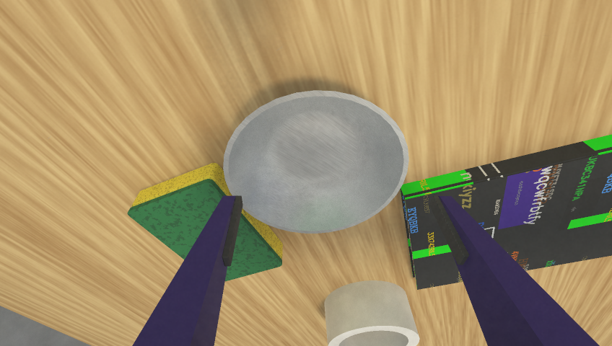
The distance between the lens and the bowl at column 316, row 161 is 20.7 cm.
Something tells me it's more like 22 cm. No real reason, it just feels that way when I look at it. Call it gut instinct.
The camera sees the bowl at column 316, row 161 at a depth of 20.7 cm.
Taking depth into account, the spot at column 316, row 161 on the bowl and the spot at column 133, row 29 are 13.1 cm apart.
